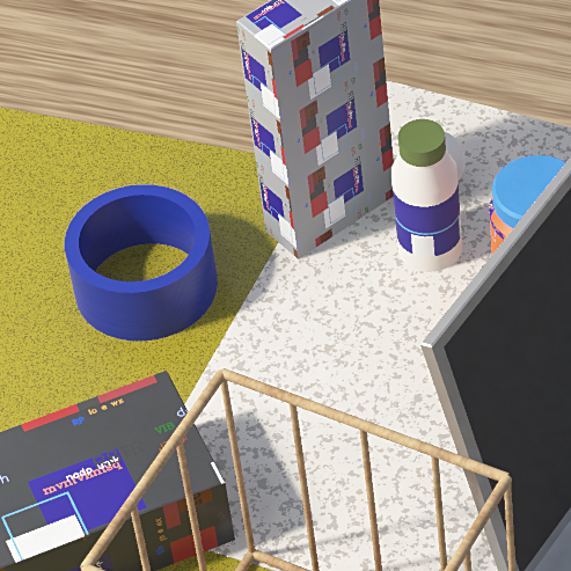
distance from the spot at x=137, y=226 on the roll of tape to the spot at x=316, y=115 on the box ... 0.16 m.
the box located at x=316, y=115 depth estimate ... 1.97 m.
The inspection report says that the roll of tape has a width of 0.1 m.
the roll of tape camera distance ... 2.21 m.
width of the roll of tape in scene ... 0.1 m.
